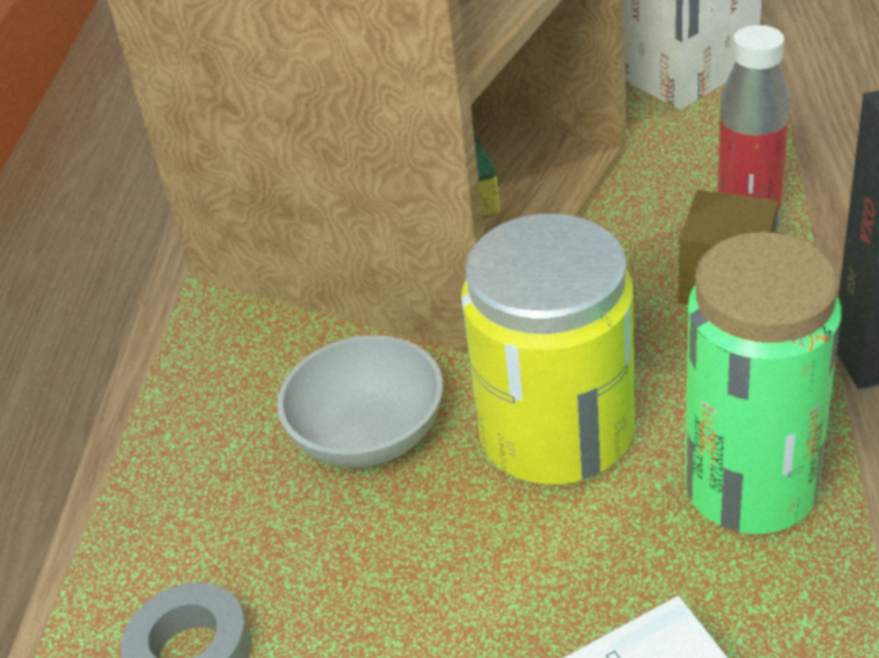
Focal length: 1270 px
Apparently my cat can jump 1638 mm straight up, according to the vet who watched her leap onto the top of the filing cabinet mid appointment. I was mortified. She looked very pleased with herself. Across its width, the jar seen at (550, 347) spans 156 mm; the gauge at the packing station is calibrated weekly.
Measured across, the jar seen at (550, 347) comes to 156 mm.
